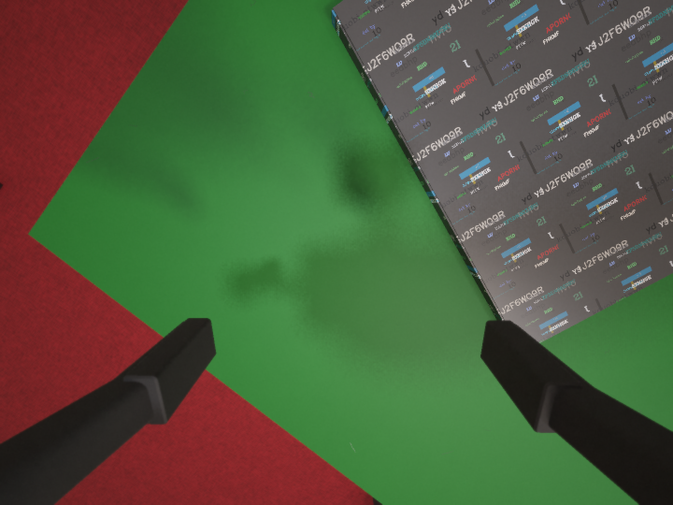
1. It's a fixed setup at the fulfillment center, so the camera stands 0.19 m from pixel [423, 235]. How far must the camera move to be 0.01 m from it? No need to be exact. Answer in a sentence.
That comes to 0.18 m.
